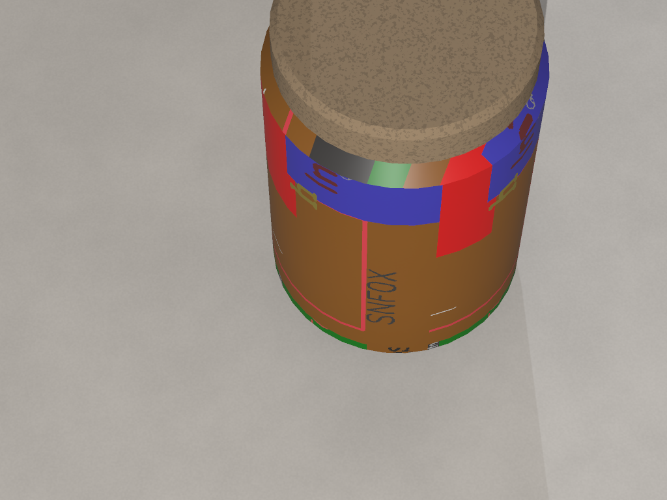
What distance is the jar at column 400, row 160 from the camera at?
Roughly 45.2 cm
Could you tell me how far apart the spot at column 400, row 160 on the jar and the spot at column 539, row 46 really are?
Roughly 4.6 cm
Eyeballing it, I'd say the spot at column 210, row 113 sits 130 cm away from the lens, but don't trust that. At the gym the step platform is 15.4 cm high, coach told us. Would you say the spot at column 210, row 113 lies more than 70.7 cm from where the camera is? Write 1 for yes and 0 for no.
0
